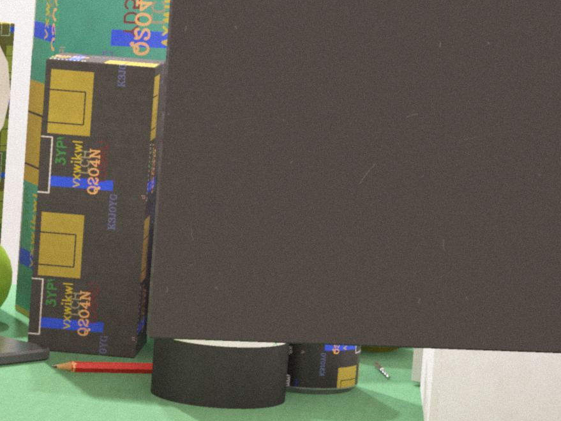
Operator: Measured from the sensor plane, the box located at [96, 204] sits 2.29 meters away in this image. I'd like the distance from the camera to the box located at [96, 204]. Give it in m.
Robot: No need to estimate: it's 2.29 meters.
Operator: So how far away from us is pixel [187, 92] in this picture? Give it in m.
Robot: The camera is 1.74 meters from pixel [187, 92].
